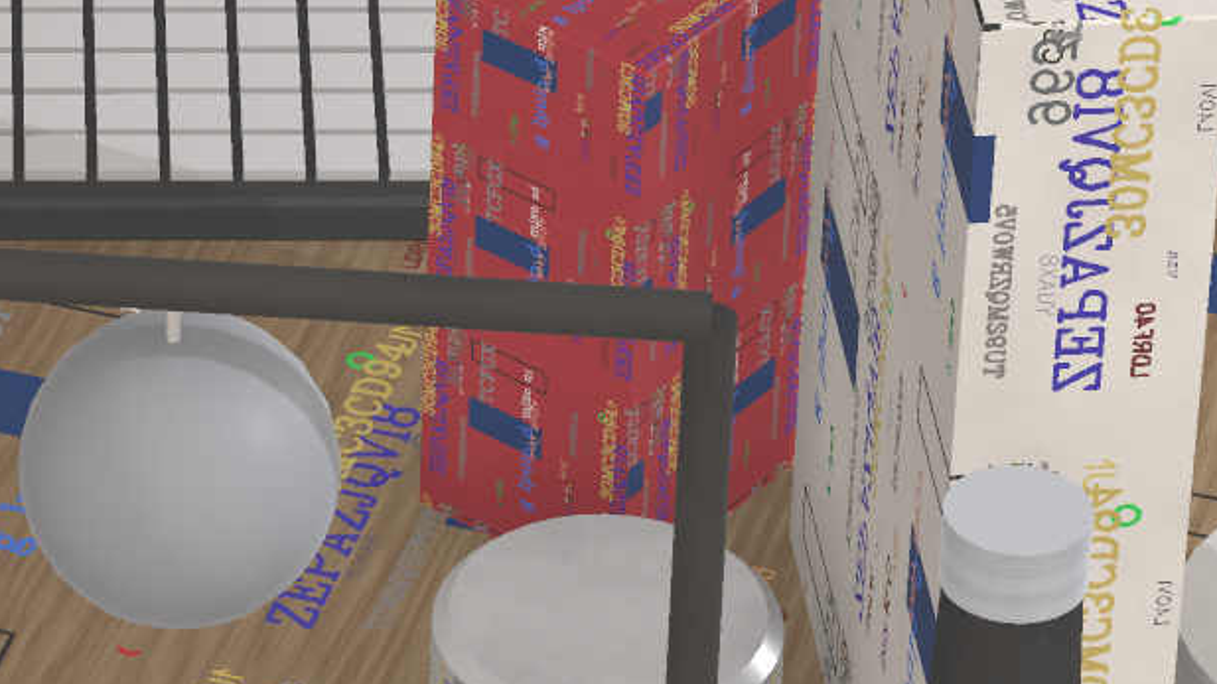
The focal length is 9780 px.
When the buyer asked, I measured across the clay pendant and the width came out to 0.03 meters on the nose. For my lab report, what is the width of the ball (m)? approximately 0.07 meters
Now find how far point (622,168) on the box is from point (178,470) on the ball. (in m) approximately 0.38 meters
